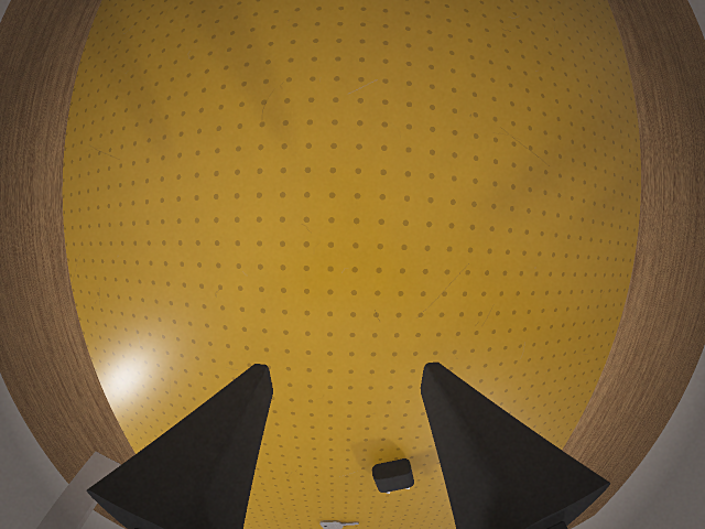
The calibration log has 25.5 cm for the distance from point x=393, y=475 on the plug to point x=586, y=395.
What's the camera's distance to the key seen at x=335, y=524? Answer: about 26.8 cm
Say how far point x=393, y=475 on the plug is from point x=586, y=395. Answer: 25.5 cm
